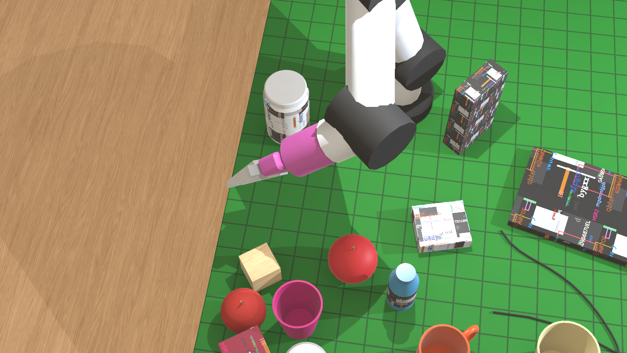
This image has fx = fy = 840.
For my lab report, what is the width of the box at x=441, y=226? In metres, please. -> Just about 0.09 metres.
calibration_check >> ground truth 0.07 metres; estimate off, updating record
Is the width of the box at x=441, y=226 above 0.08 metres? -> No
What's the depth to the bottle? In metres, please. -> That's 0.99 metres.
